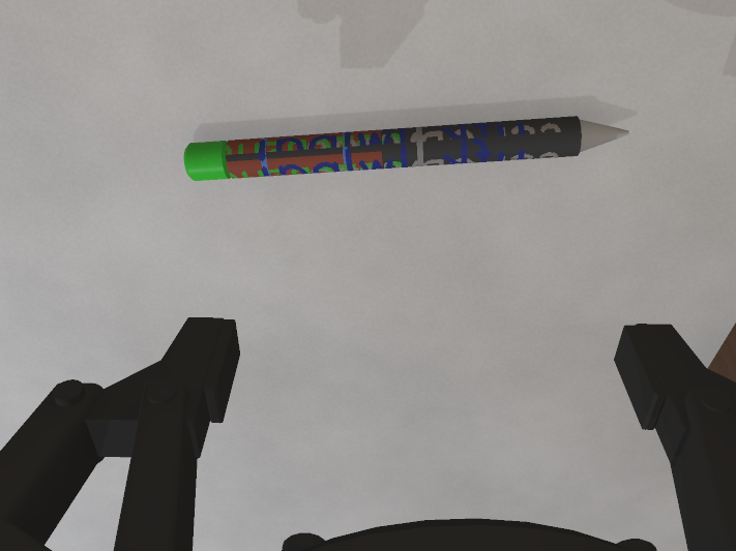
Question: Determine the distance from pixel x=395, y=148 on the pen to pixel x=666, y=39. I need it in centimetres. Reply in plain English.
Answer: Measured in 3D, the distance from pixel x=395, y=148 on the pen to pixel x=666, y=39 is 7 cm.

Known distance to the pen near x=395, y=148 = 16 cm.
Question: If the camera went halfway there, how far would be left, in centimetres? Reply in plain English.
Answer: It works out to 8 cm.

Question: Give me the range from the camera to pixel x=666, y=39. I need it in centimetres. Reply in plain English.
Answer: Pixel x=666, y=39 has a depth from the camera of 15 cm.

